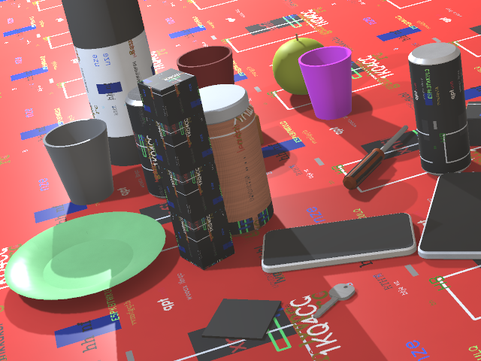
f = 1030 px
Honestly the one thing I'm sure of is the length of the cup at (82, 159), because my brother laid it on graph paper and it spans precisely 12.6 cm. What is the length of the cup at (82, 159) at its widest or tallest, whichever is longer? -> 12.6 cm
